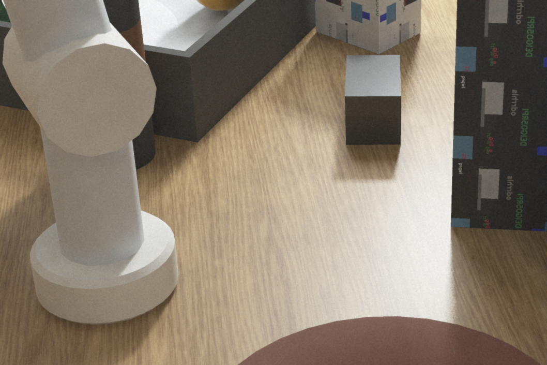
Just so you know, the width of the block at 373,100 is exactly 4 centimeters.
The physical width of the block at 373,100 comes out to 4 centimeters.
